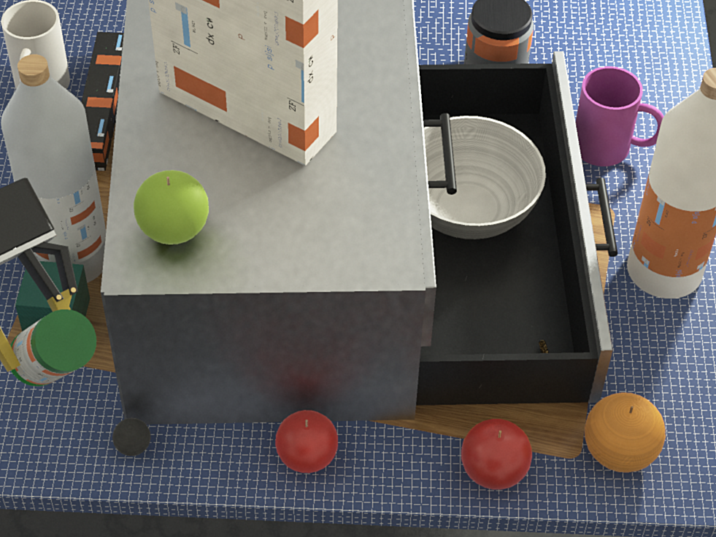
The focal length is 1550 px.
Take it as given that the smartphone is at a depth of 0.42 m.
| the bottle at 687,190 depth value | 1.63 m |
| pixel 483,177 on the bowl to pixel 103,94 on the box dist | 0.48 m |
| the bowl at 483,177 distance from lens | 1.86 m |
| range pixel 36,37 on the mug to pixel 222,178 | 0.43 m |
